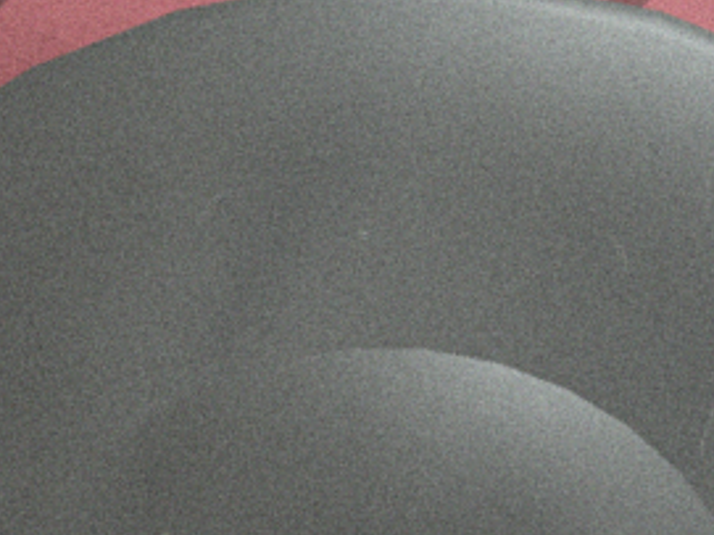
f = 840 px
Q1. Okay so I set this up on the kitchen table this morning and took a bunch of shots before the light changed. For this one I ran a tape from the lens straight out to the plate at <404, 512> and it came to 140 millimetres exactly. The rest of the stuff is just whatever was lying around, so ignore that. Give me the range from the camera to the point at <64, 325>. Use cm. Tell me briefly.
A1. In camera coordinates, the point at <64, 325> has a depth of 12.9 centimeters.

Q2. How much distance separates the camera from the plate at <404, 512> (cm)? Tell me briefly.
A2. Seen from the camera, the plate at <404, 512> lies at a depth of 14 centimeters.

